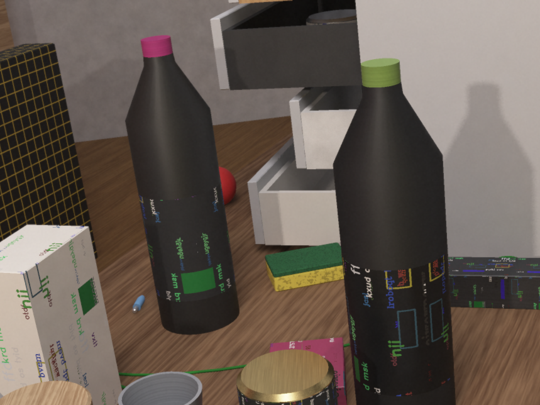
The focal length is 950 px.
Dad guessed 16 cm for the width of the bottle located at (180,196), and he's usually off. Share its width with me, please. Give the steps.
Distance ≈ 98.7 cm
Opposite edges: (138, 191), (219, 178)
Span in the image = √((219 − 138)² + (191 − 178)²) = 82 px
Physical span = distance × span in the image ÷ focal length = 98.7 × 82 ÷ 950 = 8.5 cm
